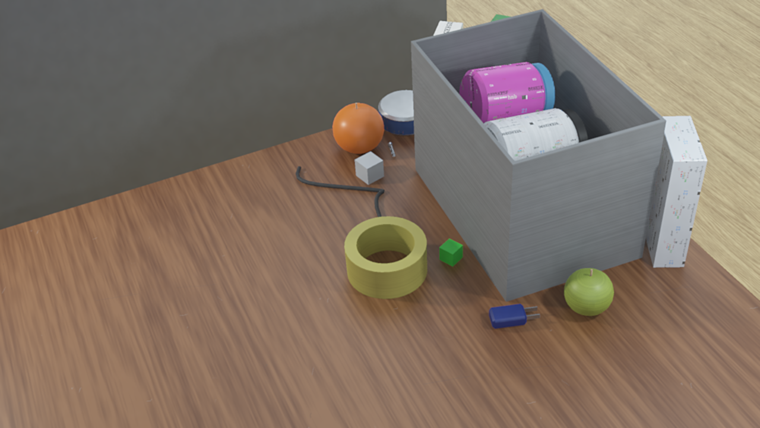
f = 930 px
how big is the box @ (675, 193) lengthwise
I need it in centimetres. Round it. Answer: 20 cm
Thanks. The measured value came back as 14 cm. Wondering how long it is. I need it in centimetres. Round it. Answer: 14 cm
